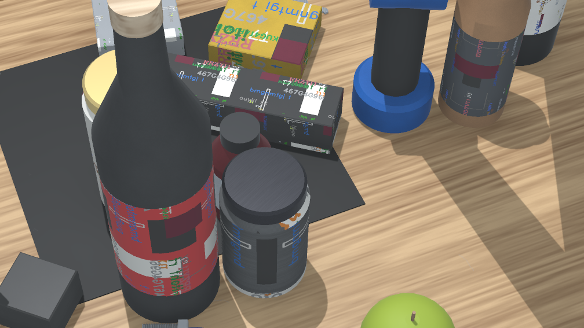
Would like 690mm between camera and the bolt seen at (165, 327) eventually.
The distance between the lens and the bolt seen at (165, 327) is 821mm.
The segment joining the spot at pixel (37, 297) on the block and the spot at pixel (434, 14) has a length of 459mm.
